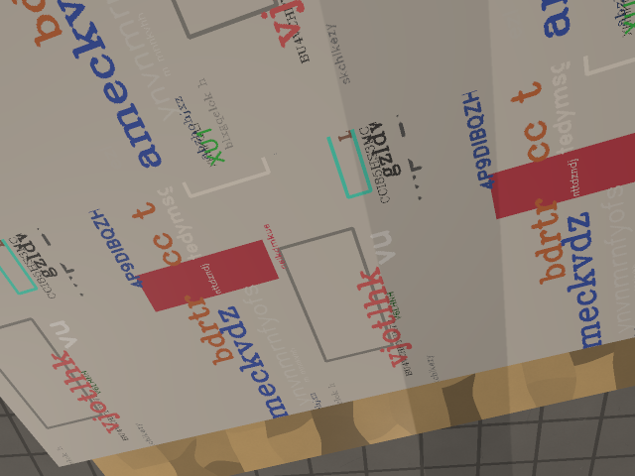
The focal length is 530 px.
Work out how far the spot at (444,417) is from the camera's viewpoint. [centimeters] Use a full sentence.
The camera sees the spot at (444,417) at a depth of 25.8cm.
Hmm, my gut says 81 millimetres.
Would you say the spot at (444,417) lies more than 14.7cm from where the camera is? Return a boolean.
True
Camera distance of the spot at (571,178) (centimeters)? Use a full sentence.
The spot at (571,178) has a depth from the camera of 19.7cm.
